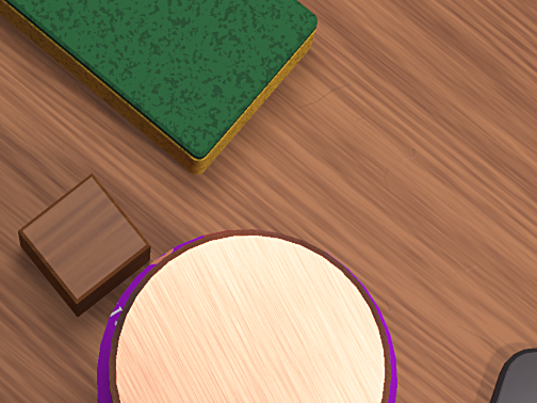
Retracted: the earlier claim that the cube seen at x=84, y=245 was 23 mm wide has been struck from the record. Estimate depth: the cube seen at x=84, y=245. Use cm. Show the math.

True span ≈ 3.2 cm
Endpoints: (45, 276), (124, 213)
Span in pixels = √((124 - 45)² + (276 - 213)²) = 101 px
Focal length ≈ 3010 px
Depth = focal length · true span / span in pixels = 3010 · 3.2 / 101 = 95.4 cm
